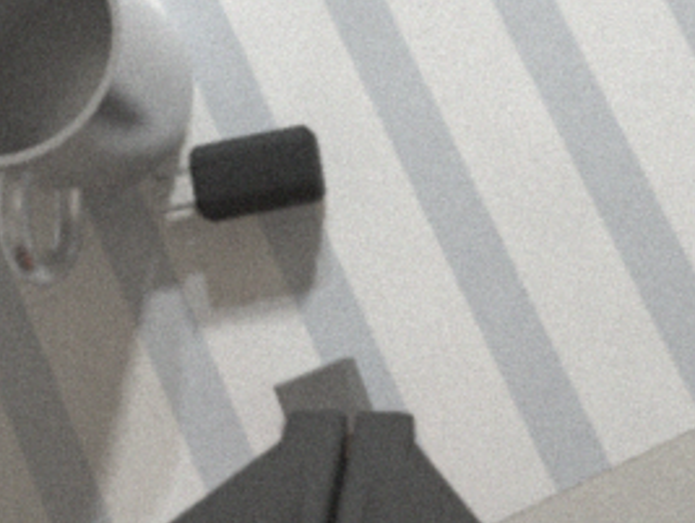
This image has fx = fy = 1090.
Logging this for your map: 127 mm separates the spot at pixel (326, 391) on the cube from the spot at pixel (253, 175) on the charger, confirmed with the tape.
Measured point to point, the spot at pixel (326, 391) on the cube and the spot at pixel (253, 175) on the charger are 127 mm apart.
